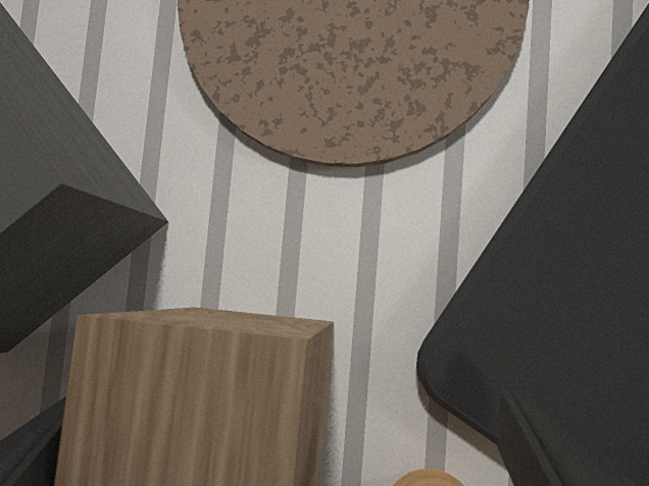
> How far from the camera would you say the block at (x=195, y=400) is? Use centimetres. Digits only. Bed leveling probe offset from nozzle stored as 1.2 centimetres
8.2
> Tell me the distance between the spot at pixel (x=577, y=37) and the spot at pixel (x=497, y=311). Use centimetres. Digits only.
7.3
